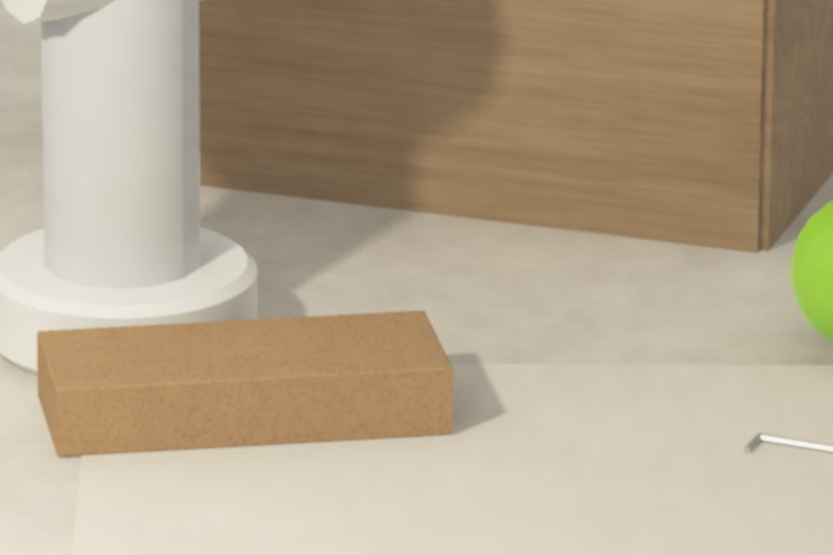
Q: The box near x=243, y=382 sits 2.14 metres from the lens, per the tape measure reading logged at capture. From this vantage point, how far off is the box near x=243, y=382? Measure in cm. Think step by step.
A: Distance from the camera = 214.0 cm, as given
There's nothing to calculate: the depth is 214.0 cm.
